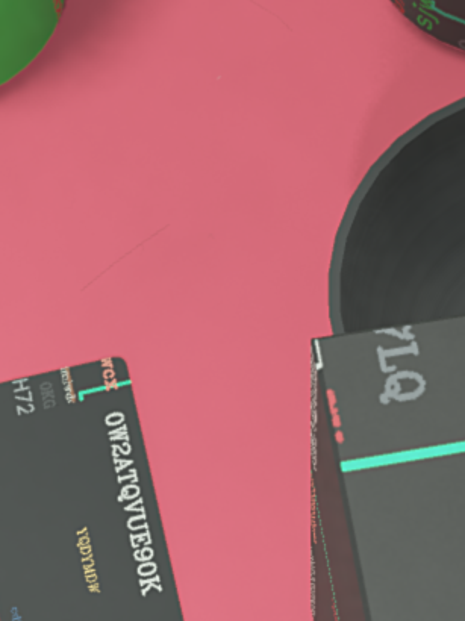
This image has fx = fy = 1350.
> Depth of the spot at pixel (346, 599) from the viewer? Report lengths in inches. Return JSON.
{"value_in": 8.2}
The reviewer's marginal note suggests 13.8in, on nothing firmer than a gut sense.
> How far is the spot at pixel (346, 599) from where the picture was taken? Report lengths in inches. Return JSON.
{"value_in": 8.2}
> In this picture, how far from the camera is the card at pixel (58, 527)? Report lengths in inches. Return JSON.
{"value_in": 14.2}
